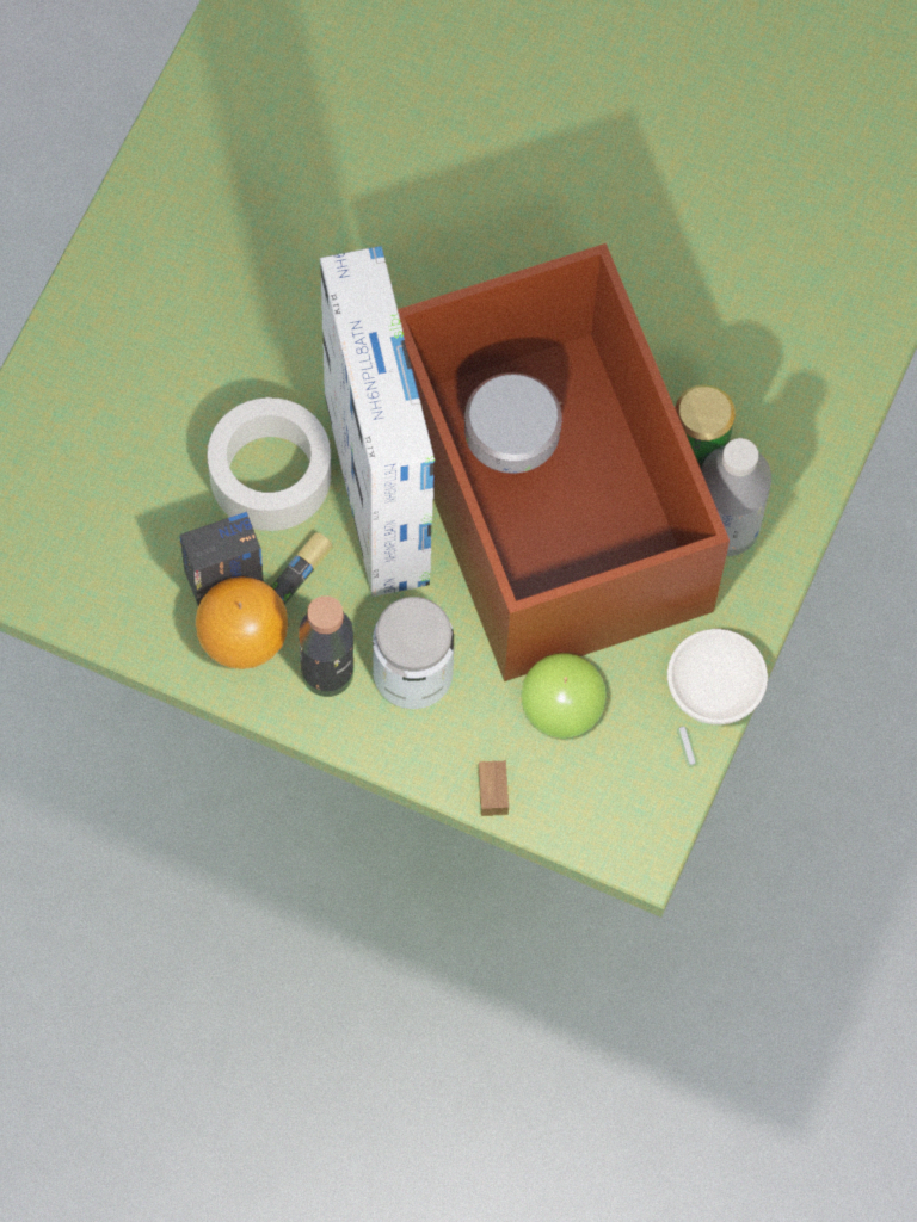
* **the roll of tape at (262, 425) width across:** 0.11 meters
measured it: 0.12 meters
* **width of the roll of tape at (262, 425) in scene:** 0.12 meters
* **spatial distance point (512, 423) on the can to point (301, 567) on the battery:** 0.26 meters
